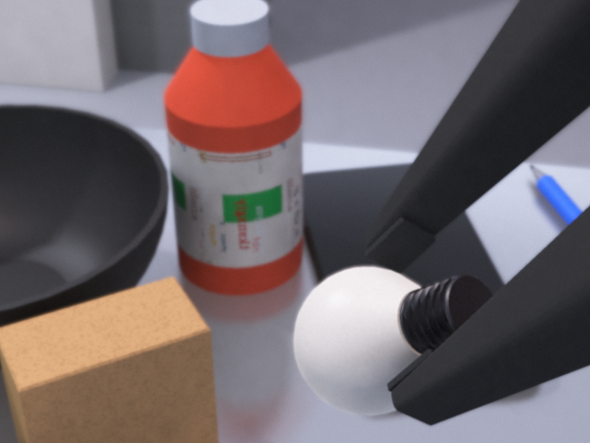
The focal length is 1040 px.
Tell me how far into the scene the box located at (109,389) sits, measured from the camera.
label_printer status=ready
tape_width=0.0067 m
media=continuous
Its depth is about 0.334 m.
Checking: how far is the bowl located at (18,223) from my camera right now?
I'd estimate 0.471 m.
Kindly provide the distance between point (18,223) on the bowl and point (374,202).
Approximately 0.163 m.
